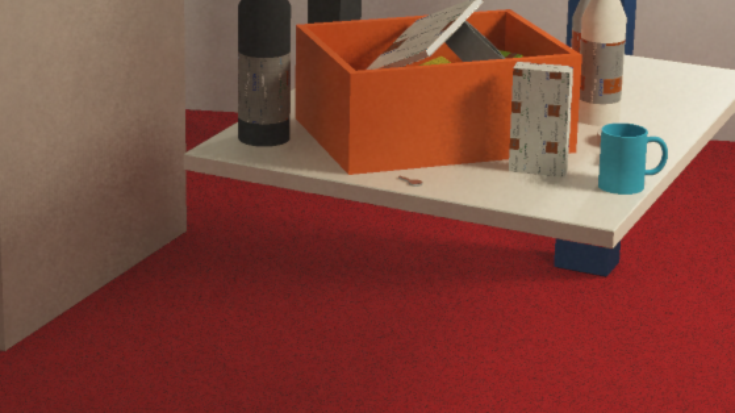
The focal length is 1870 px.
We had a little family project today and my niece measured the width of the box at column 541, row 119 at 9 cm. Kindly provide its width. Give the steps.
Real span = 9.0 cm (from the question)
Answer: 9.0 cm
